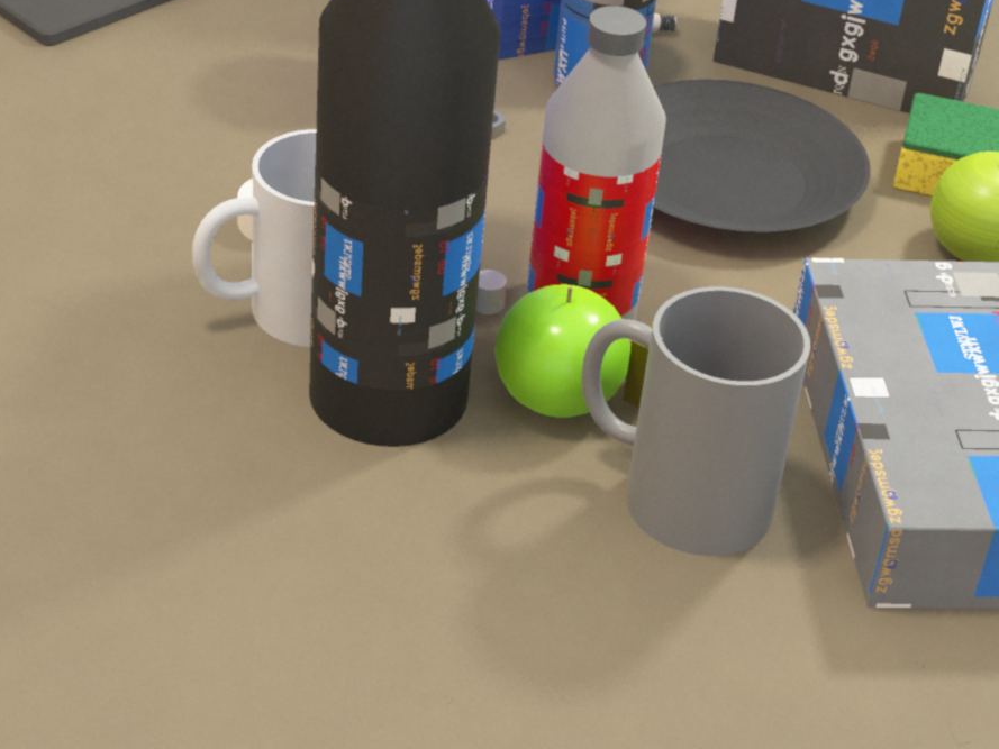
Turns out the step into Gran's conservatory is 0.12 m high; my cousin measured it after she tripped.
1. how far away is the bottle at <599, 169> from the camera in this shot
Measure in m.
About 1.109 metres.
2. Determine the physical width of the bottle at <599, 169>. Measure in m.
About 0.064 metres.
